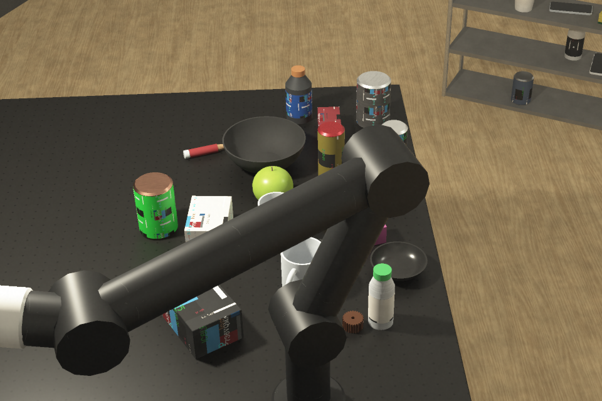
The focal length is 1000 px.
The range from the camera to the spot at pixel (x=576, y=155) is 352 cm.
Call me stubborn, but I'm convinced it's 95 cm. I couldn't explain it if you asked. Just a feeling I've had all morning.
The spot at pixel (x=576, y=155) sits 352 cm from the camera.
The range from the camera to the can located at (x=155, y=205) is 184.1 cm.
